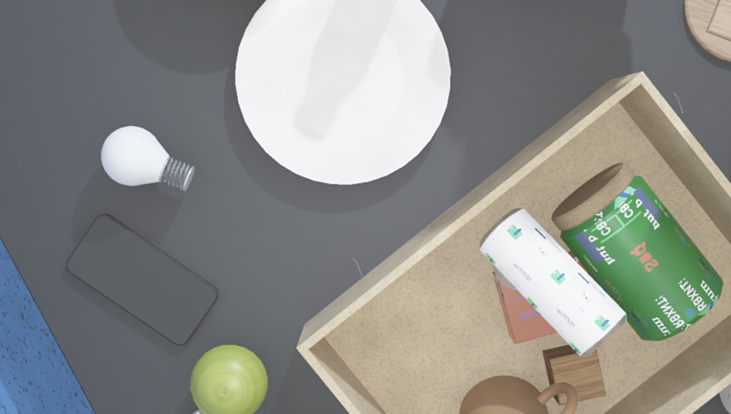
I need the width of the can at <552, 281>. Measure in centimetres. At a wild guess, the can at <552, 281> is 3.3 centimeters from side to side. 5.1 centimeters
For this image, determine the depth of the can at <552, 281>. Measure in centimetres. 87.5 centimeters
